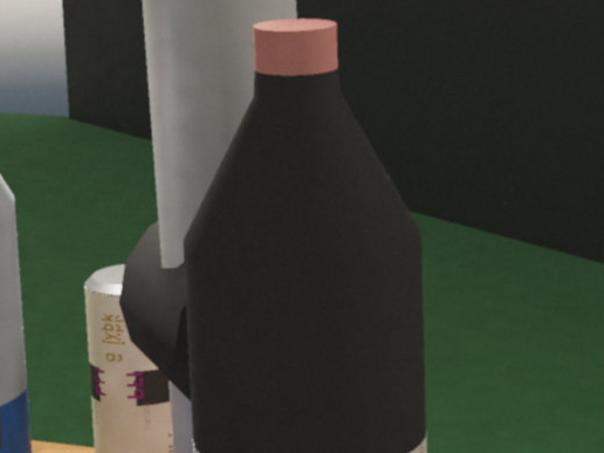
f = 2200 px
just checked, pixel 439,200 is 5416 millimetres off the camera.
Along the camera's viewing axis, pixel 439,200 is 5416 millimetres out.
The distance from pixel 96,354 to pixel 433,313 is 3317 millimetres.
